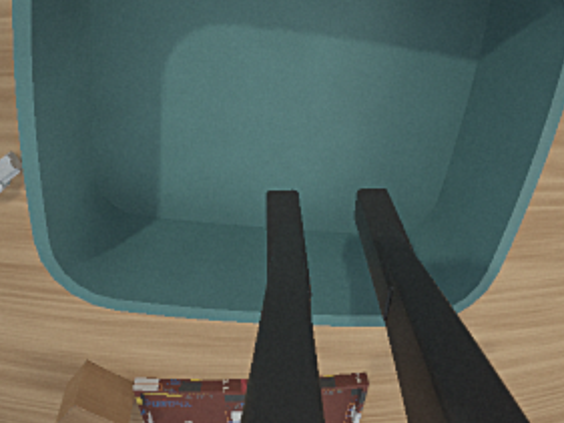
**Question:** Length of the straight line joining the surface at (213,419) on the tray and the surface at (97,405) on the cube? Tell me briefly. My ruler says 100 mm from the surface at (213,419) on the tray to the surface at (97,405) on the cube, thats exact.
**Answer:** It's 100 mm, as stated.

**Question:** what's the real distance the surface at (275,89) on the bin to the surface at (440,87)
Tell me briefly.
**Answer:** I get 80 mm.

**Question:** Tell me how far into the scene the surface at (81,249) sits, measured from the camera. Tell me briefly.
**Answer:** Depth: 193 mm.

